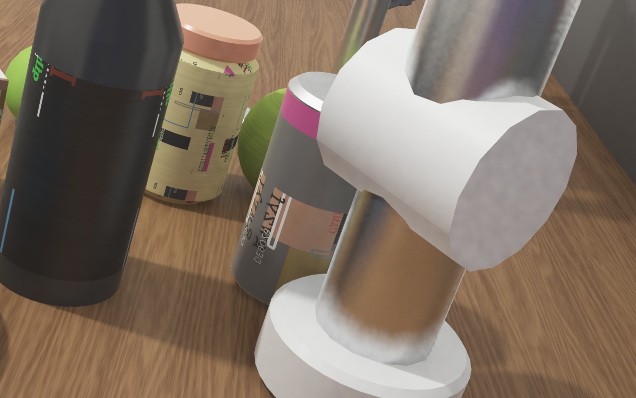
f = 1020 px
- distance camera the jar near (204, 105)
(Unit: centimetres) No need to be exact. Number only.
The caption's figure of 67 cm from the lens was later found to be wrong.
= 61
